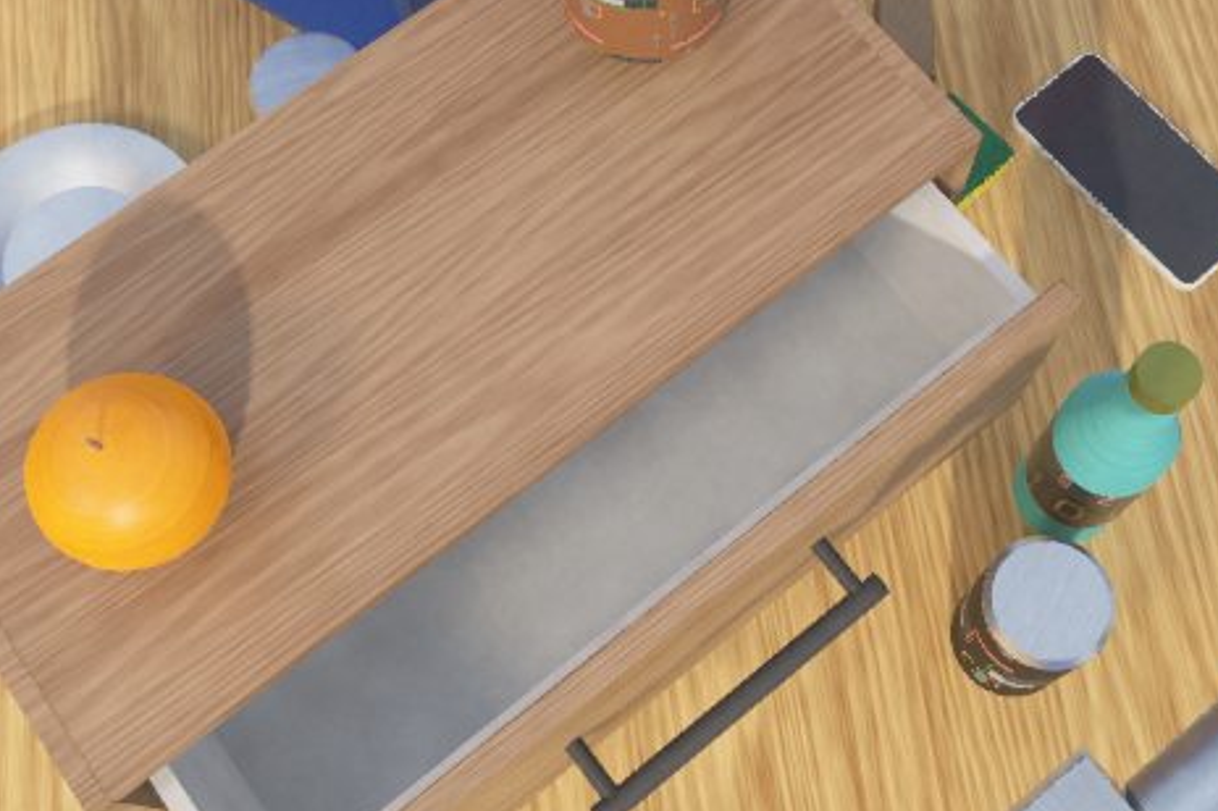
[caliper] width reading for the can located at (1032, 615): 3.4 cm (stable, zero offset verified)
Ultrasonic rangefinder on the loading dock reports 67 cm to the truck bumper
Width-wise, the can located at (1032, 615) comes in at 3.4 cm.
